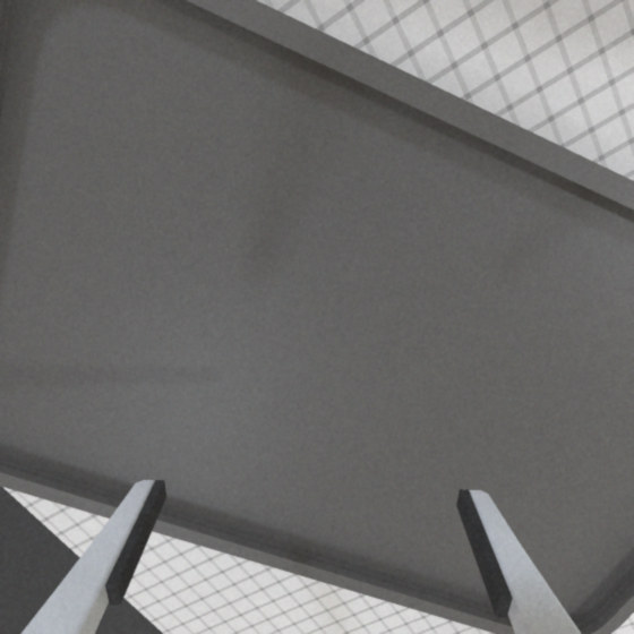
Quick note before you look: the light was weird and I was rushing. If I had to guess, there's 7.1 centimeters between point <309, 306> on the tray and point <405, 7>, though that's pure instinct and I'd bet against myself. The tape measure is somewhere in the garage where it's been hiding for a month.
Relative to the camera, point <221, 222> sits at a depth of 14.4 centimeters.
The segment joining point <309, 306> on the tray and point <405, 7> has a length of 9.2 centimeters.
